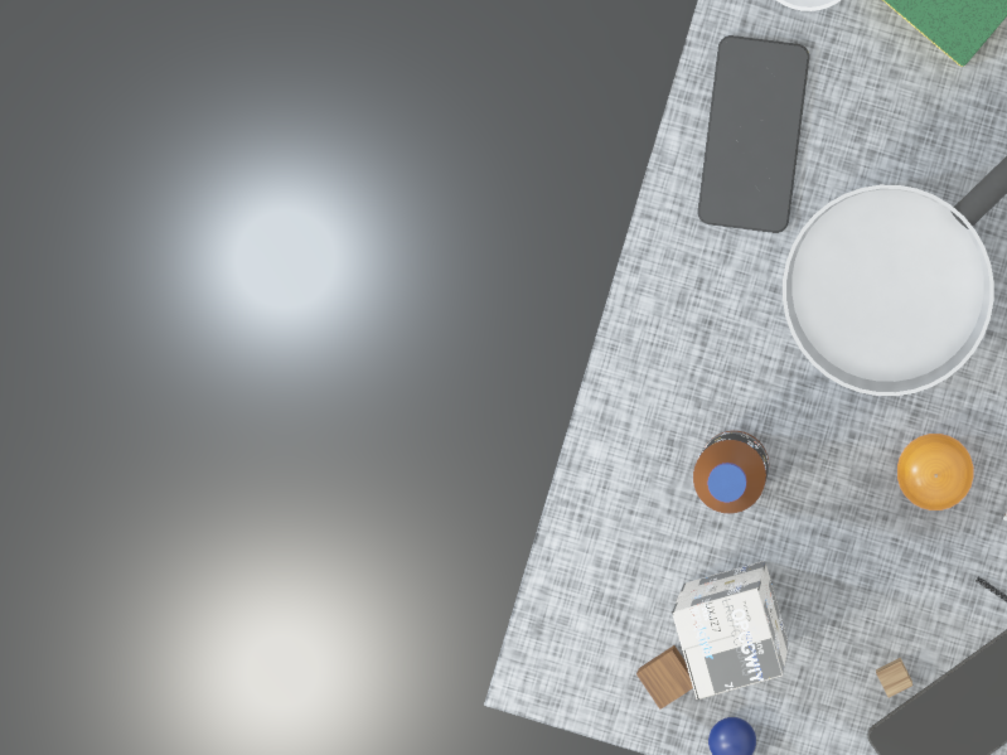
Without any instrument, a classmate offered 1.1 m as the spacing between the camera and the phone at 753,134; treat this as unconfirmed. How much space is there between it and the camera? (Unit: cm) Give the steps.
Actual size: about 15.7 cm
Endpoints: (741, 228), (765, 40)
Size in the image = sqrt((765 - 741)^2 + (228 - 40)^2) = 190 px
Focal length: about 3970 px
Depth = focal length * actual size / size in the image = 3970 * 15.7 / 190 = 328.0 cm
